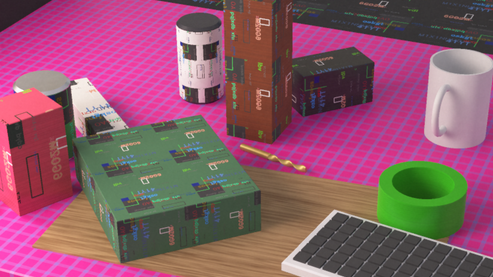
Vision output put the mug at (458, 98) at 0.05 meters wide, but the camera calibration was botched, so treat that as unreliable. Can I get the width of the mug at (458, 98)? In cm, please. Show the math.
Distance ~ 144.4 cm
Edge pixels: (427, 95), (488, 102)
Span in the image = sqrt((488 - 427)**2 + (102 - 95)**2) = 61 px
Focal length ~ 1050 px
Physical span = distance * span in the image / focal length = 144.4 * 61 / 1050 = 8.4 cm
